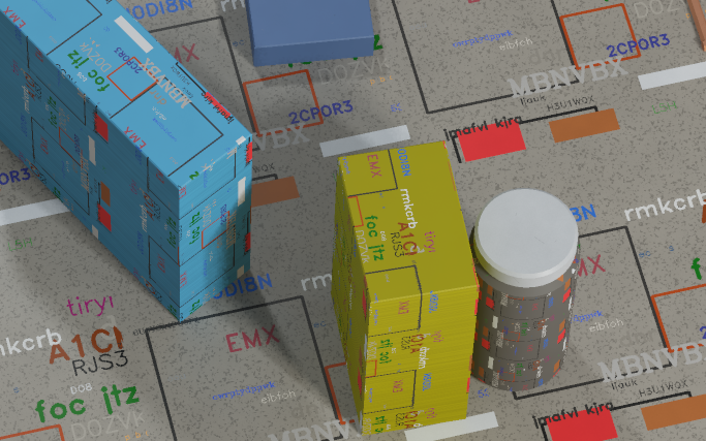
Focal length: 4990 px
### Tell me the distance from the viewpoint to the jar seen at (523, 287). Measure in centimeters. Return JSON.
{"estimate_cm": 291}

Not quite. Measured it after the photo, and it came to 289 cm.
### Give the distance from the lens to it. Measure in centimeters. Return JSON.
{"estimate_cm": 289}

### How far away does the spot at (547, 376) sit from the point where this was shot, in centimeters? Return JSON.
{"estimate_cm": 299}

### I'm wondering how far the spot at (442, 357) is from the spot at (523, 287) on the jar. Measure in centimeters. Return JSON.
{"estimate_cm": 7}

